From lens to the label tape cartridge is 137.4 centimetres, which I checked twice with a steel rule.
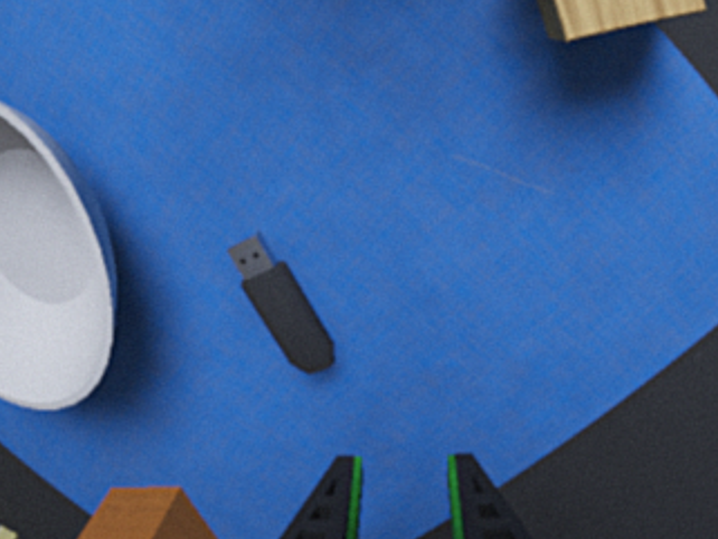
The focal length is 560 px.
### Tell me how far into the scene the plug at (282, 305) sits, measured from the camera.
~17.8 centimetres

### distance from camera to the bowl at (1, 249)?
~20.1 centimetres

